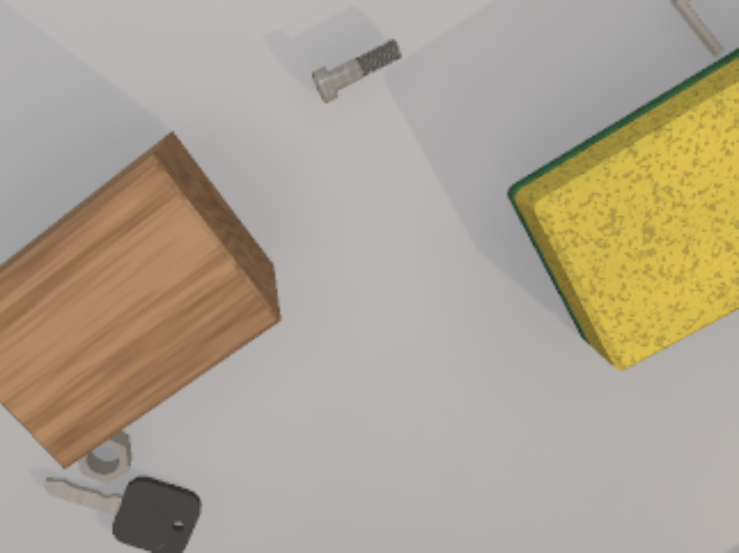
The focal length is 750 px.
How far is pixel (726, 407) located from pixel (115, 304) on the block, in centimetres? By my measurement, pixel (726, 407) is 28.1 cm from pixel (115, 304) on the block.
28.1
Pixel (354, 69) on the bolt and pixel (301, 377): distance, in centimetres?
13.1
